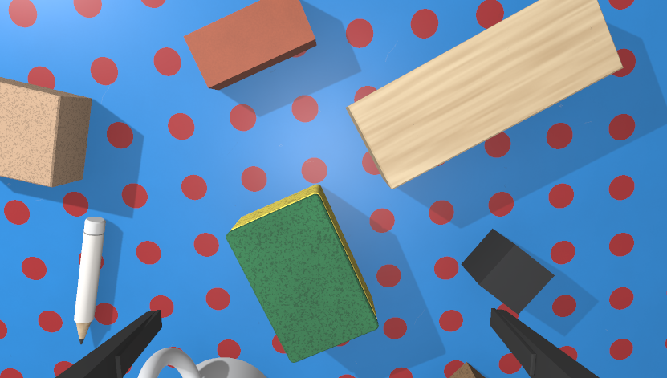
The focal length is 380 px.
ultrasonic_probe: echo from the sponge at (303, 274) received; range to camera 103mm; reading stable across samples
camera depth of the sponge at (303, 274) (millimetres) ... 103
